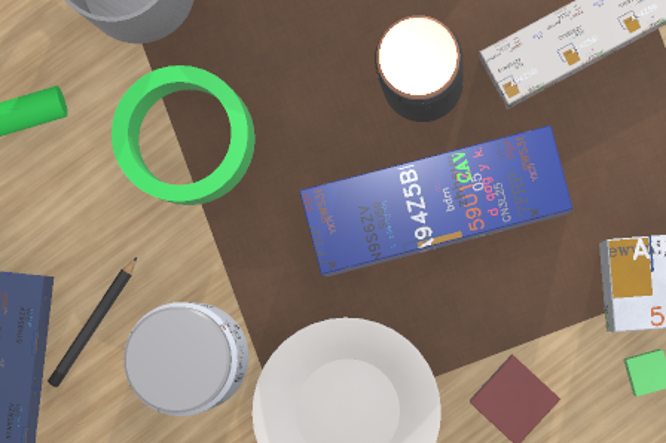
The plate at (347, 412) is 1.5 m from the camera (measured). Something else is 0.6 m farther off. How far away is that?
2.1 m
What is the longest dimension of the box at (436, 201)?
about 0.2 m
